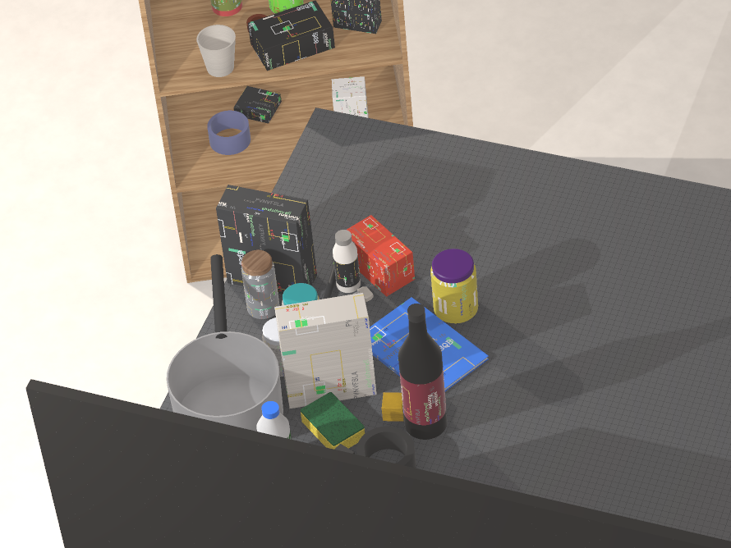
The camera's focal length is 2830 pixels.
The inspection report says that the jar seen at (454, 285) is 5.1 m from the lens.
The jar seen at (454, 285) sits 5.1 m from the camera.
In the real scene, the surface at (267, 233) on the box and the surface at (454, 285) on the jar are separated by 0.4 m, point to point.
